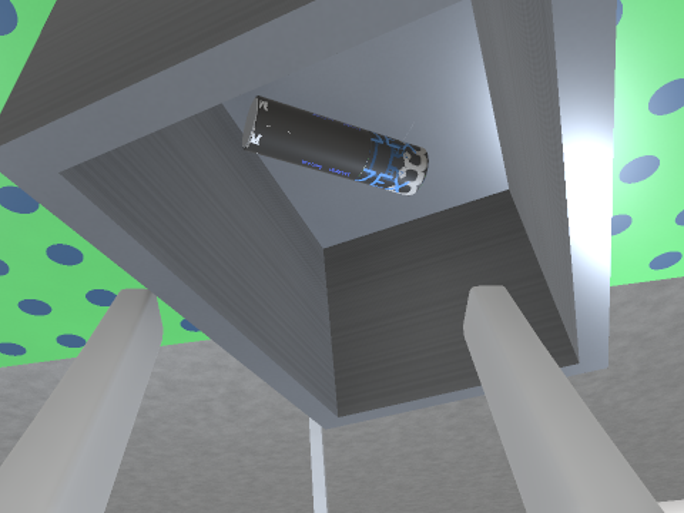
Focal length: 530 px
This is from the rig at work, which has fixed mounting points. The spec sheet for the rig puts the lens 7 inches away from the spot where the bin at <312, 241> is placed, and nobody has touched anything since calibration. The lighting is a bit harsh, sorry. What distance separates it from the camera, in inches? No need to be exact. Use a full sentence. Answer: The distance from the camera to the bin at <312, 241> is 7 inches.
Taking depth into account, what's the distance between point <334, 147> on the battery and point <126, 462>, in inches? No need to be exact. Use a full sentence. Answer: From point <334, 147> on the battery to point <126, 462> it is 103 inches.
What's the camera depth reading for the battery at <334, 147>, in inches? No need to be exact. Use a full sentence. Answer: The camera is separated from the battery at <334, 147> by 5 inches.
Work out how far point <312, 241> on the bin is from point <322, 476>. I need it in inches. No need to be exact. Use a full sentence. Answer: The 3D distance between point <312, 241> on the bin and point <322, 476> comes to 48 inches.
